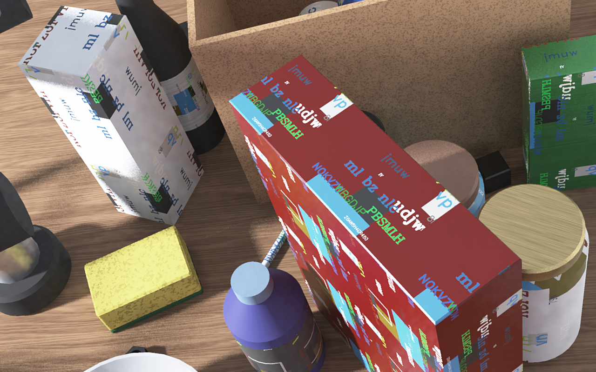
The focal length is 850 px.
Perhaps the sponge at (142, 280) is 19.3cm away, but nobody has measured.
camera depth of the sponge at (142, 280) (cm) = 77.3
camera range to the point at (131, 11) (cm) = 75.5
